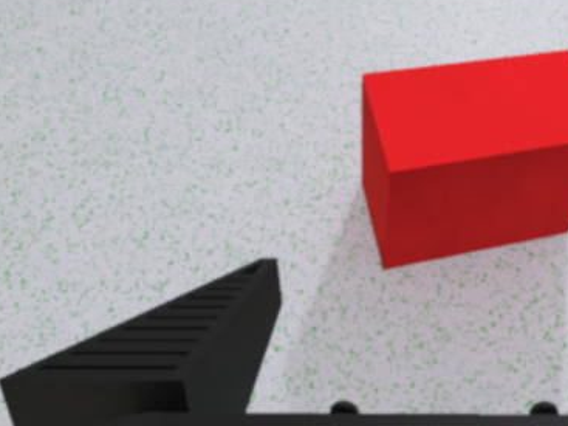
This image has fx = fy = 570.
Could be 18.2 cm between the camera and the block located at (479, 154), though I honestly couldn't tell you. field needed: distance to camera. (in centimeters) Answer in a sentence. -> The scene depth at the block located at (479, 154) is 17.5 cm.
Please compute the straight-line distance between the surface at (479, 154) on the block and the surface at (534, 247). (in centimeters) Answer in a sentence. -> Going straight from the surface at (479, 154) on the block to the surface at (534, 247) covers 7.5 cm.
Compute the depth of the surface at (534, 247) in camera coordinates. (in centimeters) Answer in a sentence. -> The surface at (534, 247) is at a depth of 22.7 cm.
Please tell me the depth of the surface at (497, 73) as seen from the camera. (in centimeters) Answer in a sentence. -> The camera is separated from the surface at (497, 73) by 19.4 cm.
